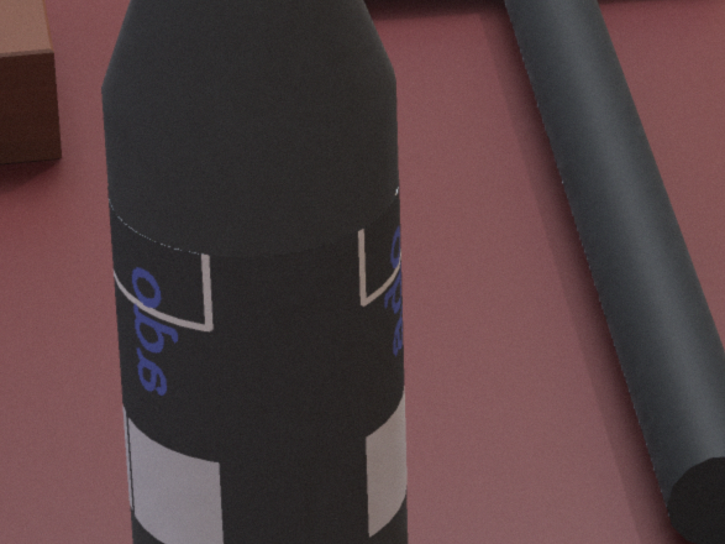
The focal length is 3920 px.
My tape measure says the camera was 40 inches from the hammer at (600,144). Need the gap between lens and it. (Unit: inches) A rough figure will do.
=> That's 40 inches.
